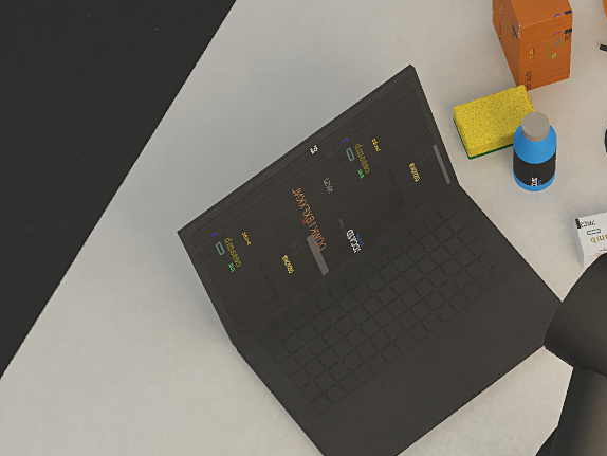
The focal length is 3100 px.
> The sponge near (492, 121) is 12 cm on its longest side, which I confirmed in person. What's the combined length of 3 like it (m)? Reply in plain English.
That comes to 0.36 meters.
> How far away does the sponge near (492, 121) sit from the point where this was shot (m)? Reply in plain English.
The depth is 4.72 meters.
